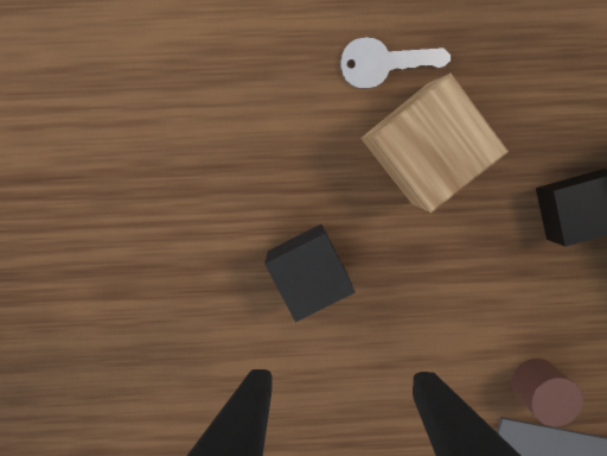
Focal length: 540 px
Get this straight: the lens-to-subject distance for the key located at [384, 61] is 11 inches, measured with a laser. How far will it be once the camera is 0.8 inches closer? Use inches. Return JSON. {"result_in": 10.2}
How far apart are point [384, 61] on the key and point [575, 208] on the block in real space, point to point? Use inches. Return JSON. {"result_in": 4.8}
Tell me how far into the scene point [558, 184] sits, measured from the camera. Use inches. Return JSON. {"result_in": 11.2}
